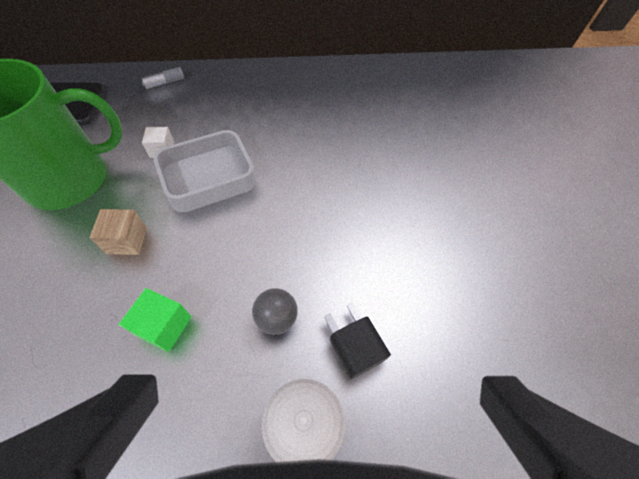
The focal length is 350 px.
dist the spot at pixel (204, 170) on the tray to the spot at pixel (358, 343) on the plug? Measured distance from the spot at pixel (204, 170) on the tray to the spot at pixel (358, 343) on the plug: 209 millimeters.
209 millimeters
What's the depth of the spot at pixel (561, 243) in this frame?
304 millimeters
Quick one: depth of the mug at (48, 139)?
257 millimeters
